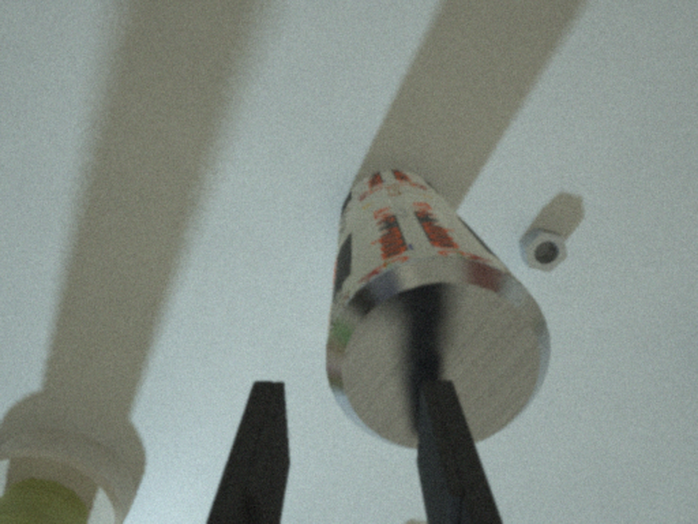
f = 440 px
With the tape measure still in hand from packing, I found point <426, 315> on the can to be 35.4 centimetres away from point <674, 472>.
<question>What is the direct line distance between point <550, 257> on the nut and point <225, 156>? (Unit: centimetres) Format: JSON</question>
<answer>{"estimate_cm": 20.6}</answer>
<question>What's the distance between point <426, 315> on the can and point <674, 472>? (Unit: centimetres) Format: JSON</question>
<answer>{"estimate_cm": 35.4}</answer>
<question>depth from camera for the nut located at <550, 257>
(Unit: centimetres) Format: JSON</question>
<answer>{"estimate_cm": 27.4}</answer>
